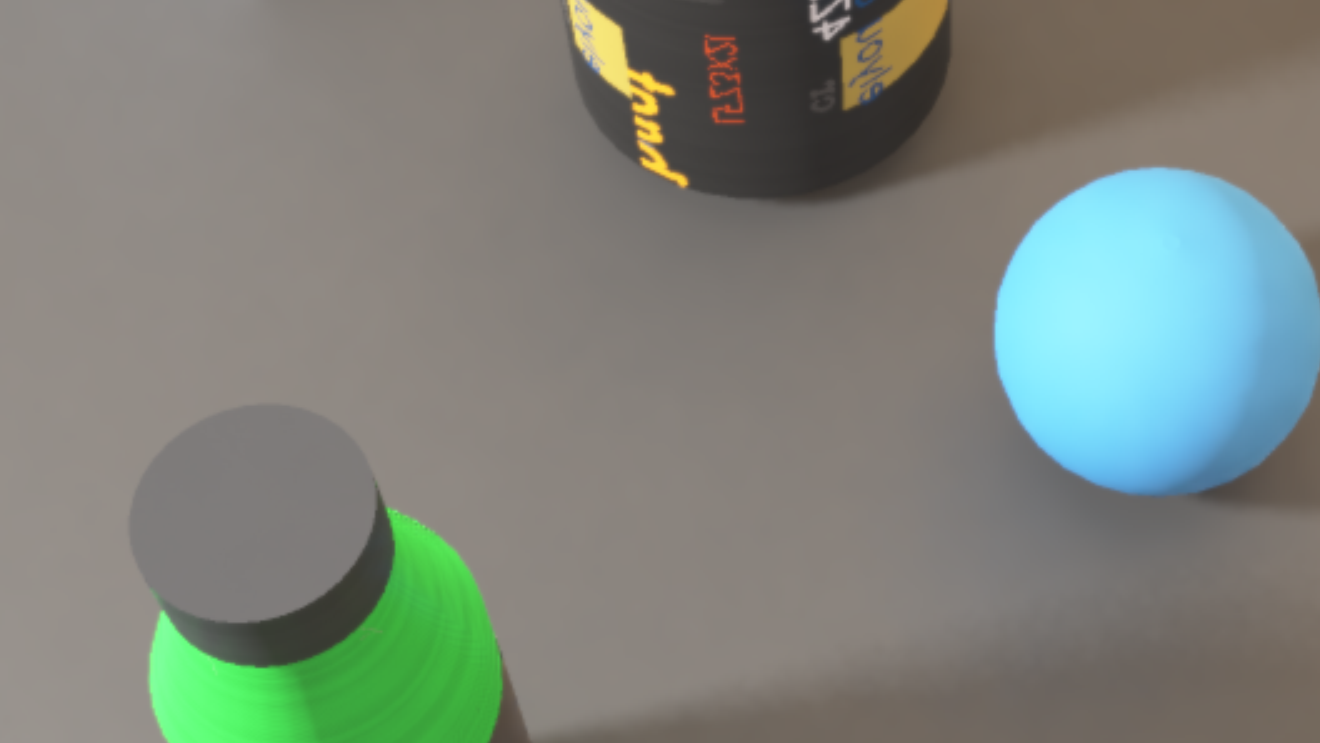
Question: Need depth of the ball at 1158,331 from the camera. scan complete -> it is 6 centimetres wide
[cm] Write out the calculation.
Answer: True size ≈ 6.0 cm (as stated)
Opposite edges: (1043, 448), (1274, 216)
Size in pixels = √((1274 - 1043)² + (448 - 216)²) = 327 px
Focal length ≈ 2670 px
Distance = focal length × true size / size in pixels = 2670 × 6.0 / 327 = 49.0 cm
